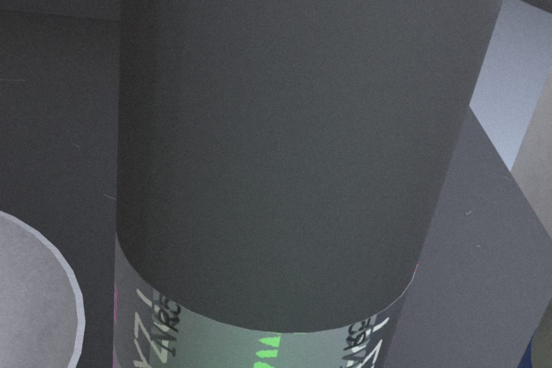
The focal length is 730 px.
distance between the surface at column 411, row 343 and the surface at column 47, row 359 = 0.19 m
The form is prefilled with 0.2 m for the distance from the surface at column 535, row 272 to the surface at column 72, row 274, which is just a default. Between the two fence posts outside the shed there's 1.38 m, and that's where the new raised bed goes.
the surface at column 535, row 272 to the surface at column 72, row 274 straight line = 0.29 m
